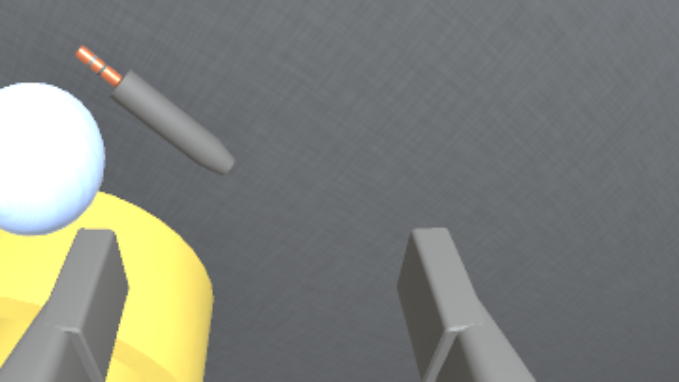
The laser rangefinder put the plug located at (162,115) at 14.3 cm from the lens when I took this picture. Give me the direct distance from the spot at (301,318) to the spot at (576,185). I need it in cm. 13.8
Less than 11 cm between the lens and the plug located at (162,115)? No.
